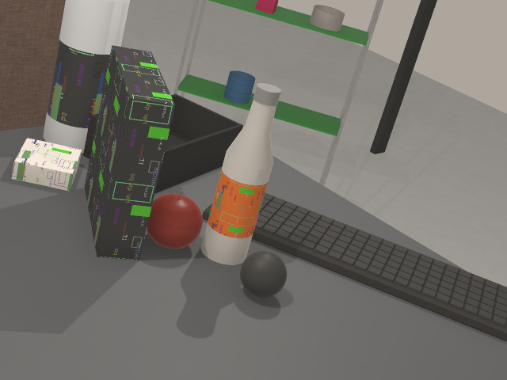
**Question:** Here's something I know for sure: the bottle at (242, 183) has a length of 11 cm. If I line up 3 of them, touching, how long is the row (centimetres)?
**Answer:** 33 centimetres

